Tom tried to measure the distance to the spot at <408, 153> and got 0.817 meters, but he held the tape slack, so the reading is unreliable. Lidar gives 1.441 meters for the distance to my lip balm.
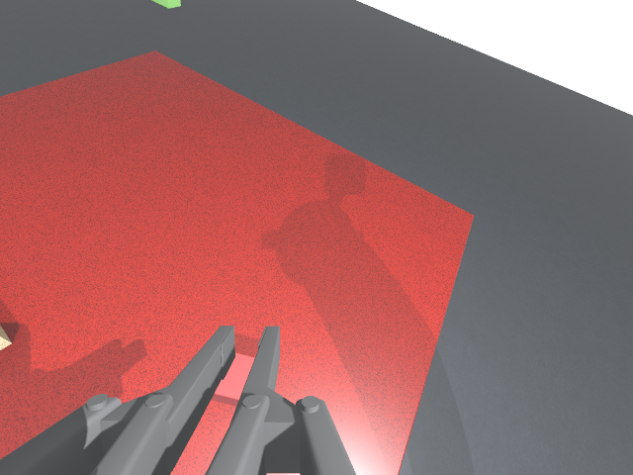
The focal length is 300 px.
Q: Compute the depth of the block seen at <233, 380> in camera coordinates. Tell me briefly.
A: It's 0.329 meters away.
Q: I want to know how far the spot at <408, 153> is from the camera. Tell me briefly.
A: I'd estimate 1.885 meters.
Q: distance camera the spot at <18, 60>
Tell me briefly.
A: Roughly 1.669 meters from the viewpoint.
